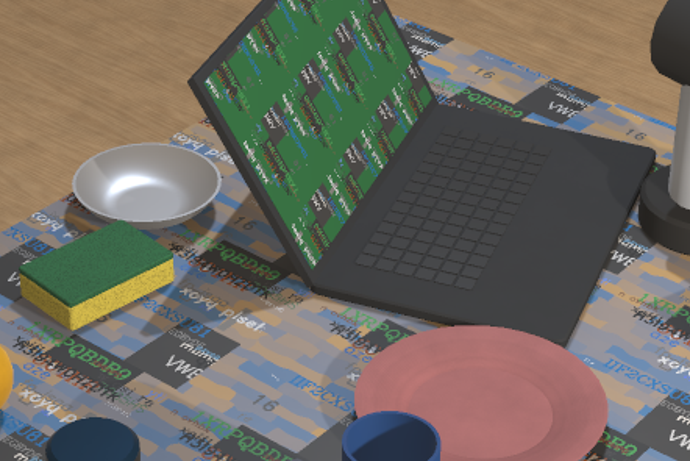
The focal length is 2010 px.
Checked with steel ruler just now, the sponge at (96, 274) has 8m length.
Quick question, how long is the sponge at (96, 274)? About 0.12m, going by the photo. Is 8m a typo?
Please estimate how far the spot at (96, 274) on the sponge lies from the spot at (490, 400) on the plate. approximately 0.37m
